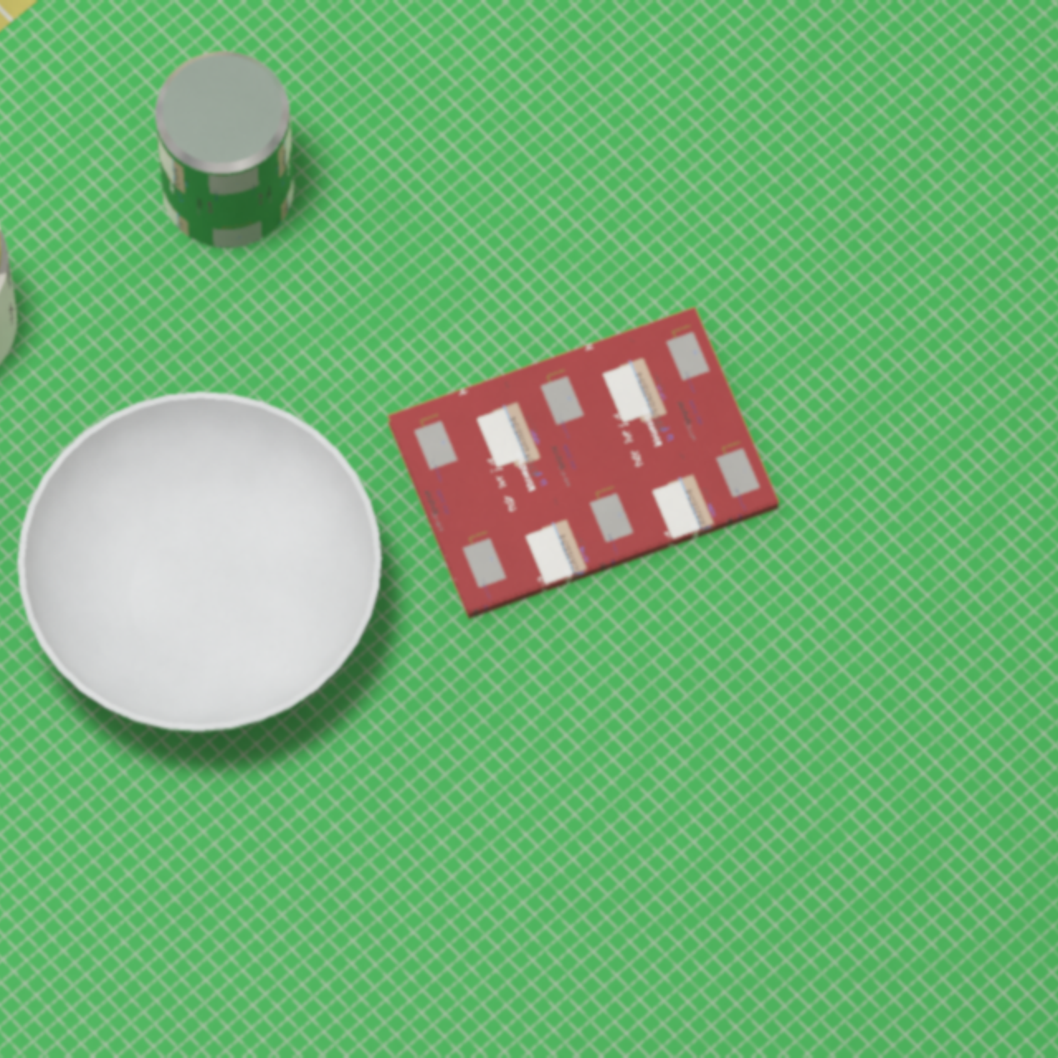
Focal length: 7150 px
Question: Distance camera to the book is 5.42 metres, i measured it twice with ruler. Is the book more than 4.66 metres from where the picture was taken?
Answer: yes

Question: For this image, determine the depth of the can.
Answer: 5.37 metres

